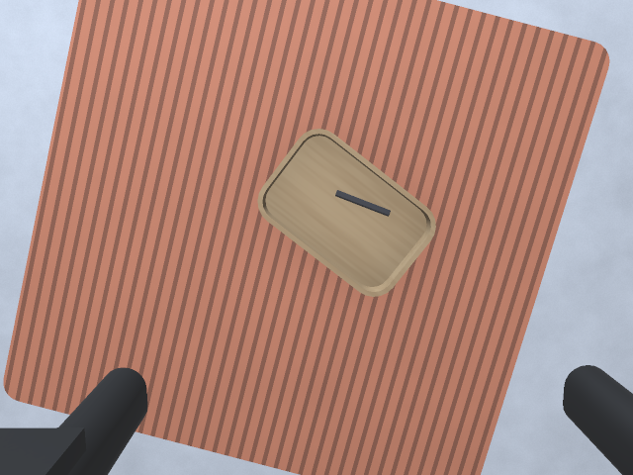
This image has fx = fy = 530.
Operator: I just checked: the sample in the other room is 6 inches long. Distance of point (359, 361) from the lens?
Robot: Its depth is about 16 inches.
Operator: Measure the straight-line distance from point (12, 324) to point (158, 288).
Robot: About 4.7 inches.
